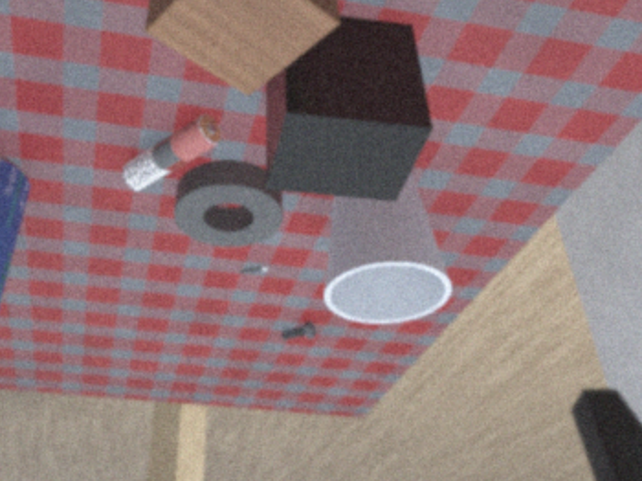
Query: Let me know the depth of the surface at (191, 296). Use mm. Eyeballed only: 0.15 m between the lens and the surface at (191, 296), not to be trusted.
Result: 565 mm.
